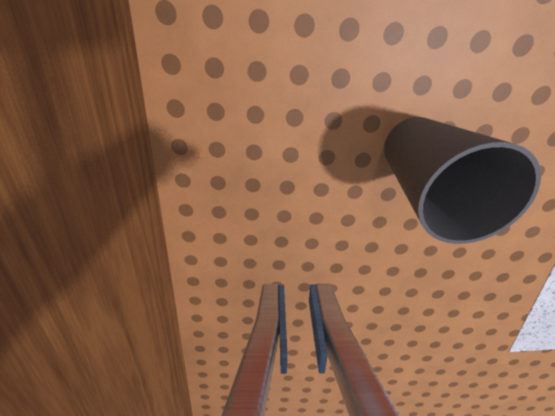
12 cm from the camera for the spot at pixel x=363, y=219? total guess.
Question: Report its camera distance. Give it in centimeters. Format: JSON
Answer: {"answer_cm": 32.7}

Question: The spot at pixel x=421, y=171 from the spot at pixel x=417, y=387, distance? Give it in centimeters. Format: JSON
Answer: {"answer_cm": 49.2}

